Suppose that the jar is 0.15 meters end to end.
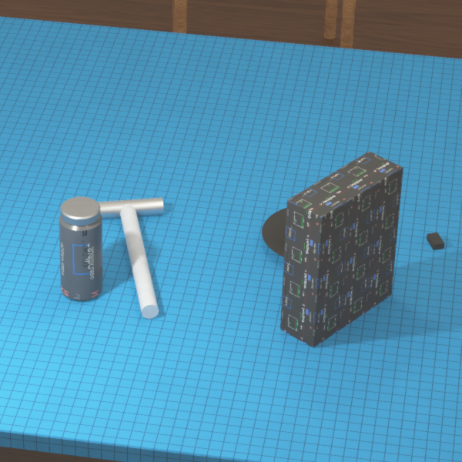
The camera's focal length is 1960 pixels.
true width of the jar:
0.06 meters
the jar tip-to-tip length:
0.15 meters
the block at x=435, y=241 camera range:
2.87 meters
